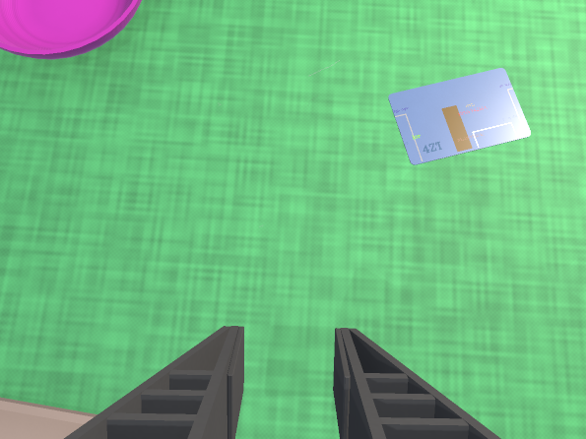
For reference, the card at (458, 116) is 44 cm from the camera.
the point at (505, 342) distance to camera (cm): 39.6
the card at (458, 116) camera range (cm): 44
